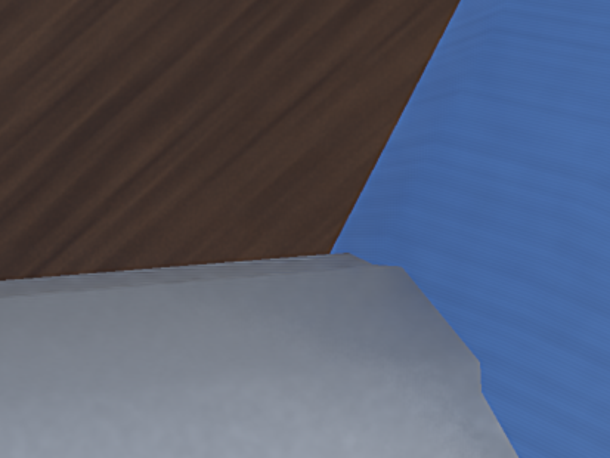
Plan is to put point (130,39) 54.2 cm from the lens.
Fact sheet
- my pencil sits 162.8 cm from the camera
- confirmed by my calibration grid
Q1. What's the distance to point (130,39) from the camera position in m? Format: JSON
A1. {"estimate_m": 0.602}

